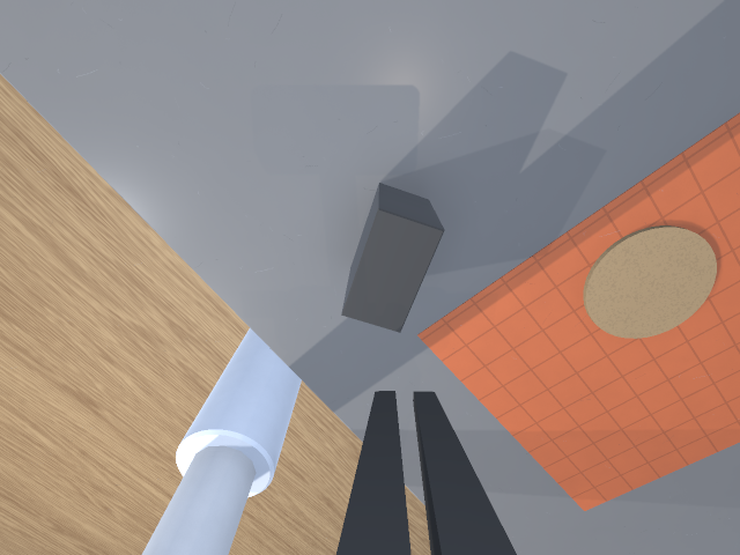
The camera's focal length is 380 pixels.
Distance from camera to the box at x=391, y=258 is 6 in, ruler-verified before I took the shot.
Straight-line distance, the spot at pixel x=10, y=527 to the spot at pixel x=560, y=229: 87 in.
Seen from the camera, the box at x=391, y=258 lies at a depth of 6 in.
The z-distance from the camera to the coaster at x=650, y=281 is 8 in.
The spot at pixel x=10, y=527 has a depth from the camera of 57 in.
